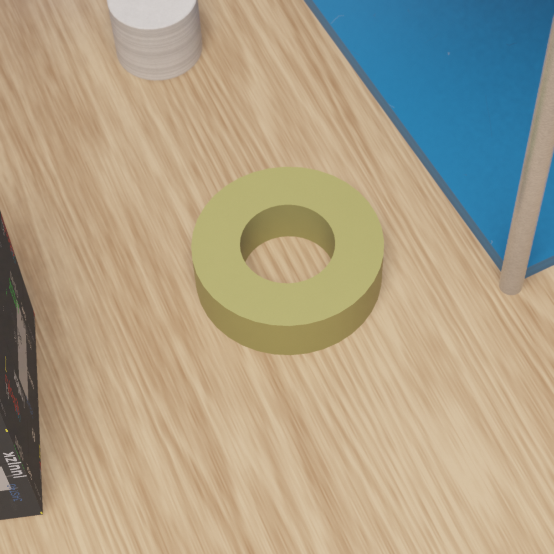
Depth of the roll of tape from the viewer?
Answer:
That's 0.446 meters.
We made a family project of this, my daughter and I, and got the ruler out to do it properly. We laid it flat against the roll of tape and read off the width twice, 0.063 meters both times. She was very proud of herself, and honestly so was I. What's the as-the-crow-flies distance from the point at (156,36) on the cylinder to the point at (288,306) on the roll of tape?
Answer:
0.123 meters
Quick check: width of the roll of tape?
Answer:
That's given as 0.063 meters.
